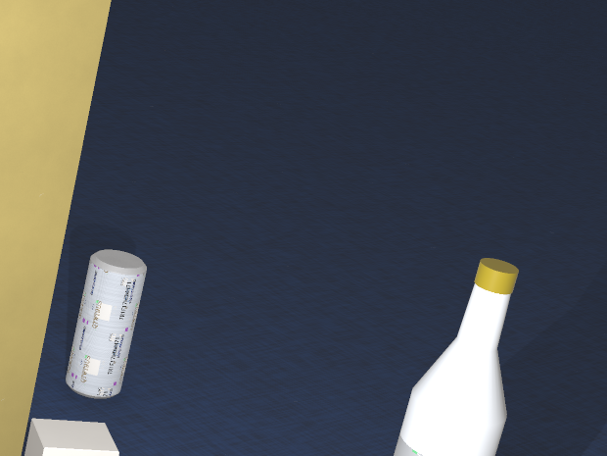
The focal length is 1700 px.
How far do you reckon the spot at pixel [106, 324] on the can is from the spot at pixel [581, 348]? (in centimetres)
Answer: 72 cm
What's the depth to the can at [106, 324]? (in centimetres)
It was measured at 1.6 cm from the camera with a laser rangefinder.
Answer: About 157.5 cm, going by the photo. Is 1.6 cm a typo?
